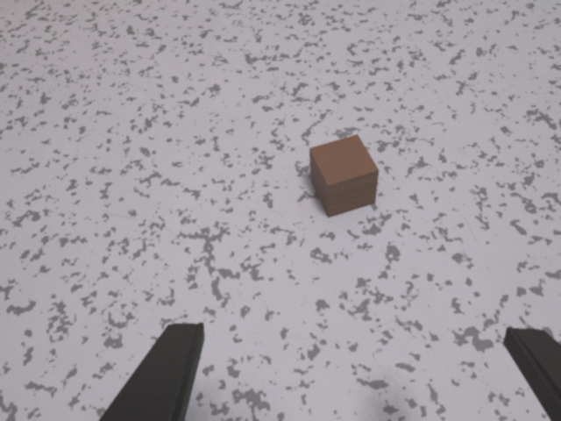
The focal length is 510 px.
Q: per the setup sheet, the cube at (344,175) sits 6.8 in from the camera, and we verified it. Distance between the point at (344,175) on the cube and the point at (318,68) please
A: 3.3 in
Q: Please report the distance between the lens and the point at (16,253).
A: 7.4 in
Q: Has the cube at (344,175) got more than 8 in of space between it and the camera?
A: no
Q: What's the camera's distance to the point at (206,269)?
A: 7 in
